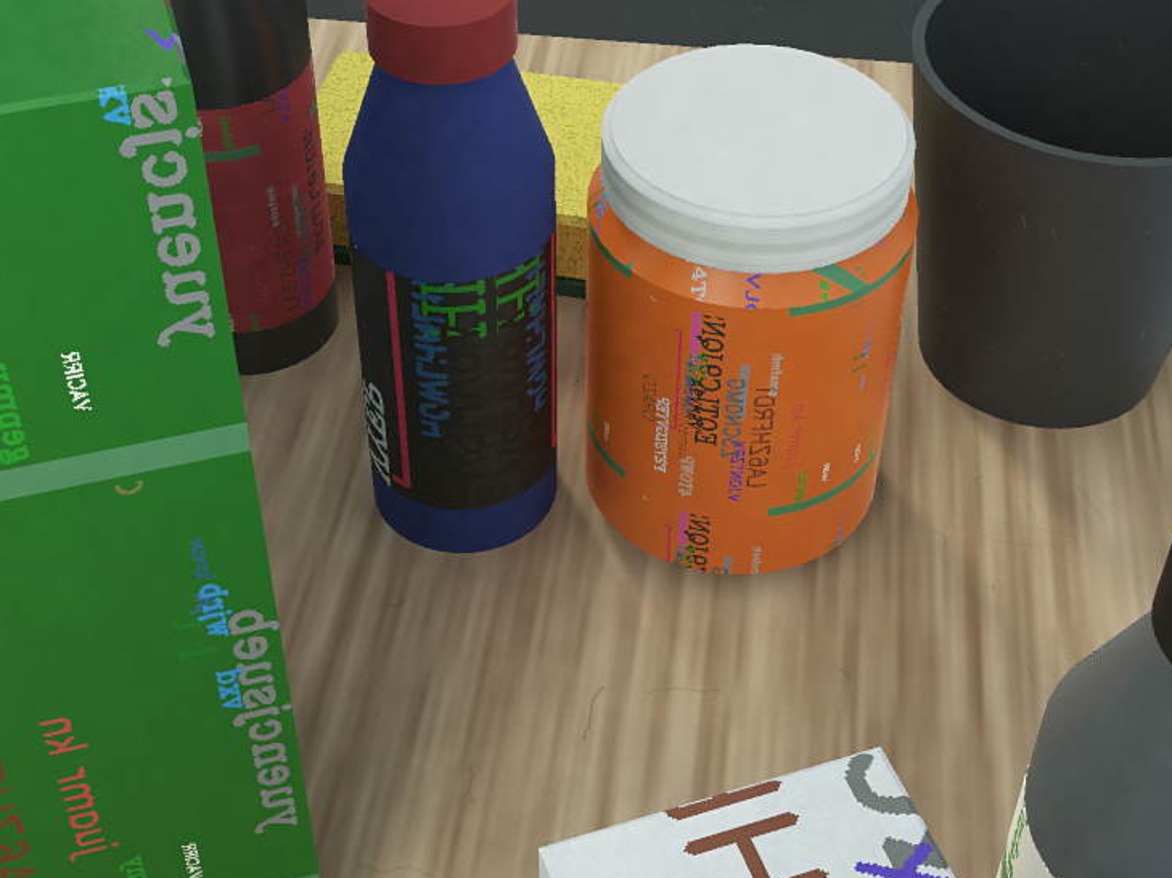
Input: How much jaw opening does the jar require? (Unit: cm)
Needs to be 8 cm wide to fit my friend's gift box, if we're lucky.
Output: Approximately 7 cm.
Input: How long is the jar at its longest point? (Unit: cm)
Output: Approximately 12 cm.
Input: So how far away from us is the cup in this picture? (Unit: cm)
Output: Approximately 42 cm.
